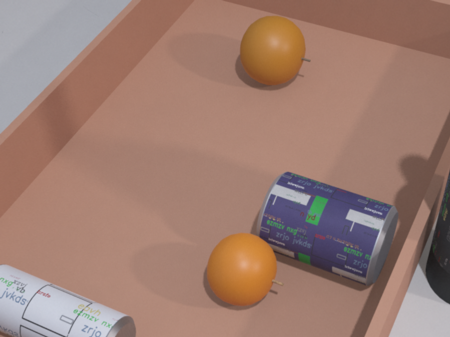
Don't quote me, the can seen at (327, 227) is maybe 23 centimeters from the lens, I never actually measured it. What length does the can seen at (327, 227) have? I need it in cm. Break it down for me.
Depth ≈ 64.9 cm
Endpoints: (262, 206), (390, 249)
Size in pixels = √((390 − 262)² + (249 − 206)²) = 135 px
Focal length ≈ 740 px
True size = depth × size in pixels ÷ focal length = 64.9 × 135 ÷ 740 = 11.8 cm
